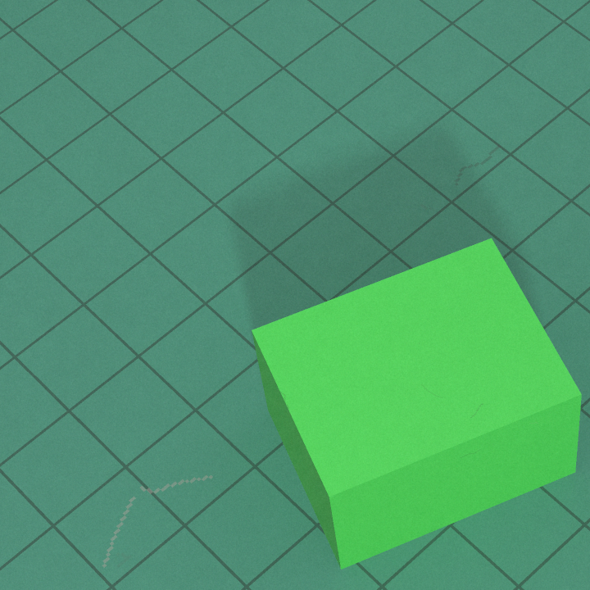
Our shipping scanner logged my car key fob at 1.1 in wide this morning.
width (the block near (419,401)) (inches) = 1.9
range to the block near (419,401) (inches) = 11.5
